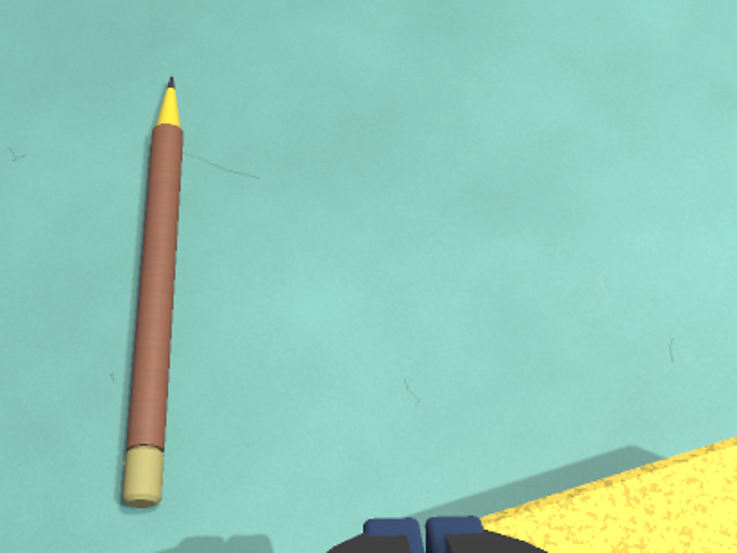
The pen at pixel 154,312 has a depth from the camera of 24 cm.
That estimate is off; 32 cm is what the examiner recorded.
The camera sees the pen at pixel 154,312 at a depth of 32 cm.
